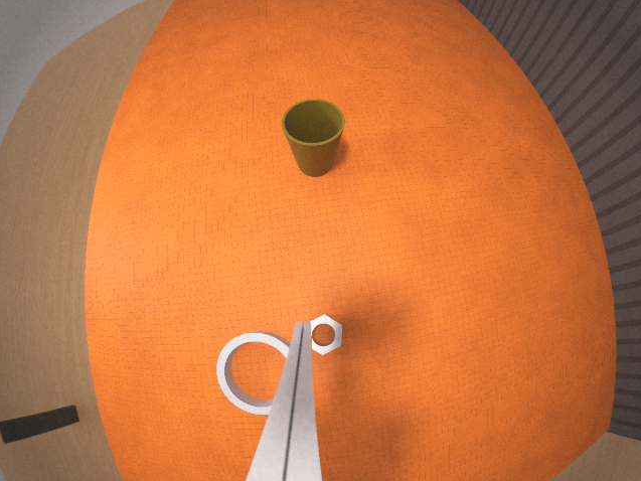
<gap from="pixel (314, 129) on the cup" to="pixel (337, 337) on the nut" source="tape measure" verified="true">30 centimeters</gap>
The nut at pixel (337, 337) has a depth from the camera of 32 centimeters.
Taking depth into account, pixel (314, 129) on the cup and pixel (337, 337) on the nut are 30 centimeters apart.
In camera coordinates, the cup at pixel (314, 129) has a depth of 37 centimeters.
